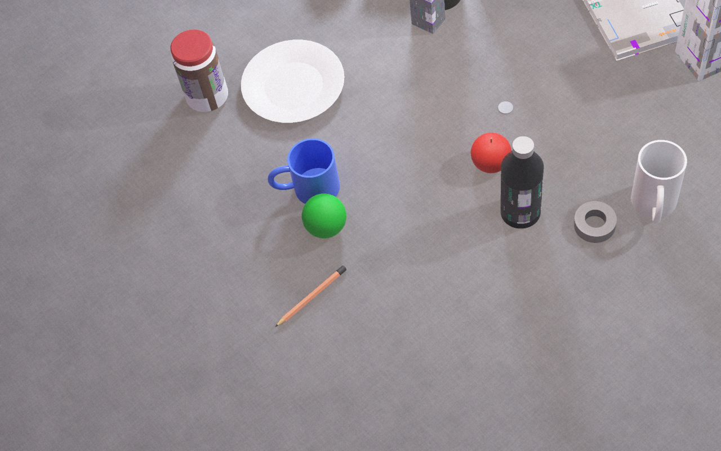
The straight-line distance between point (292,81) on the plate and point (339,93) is 0.09 m.
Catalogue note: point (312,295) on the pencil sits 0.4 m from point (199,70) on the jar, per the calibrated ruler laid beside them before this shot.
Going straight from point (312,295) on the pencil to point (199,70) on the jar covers 0.4 m.
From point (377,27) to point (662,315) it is 0.69 m.
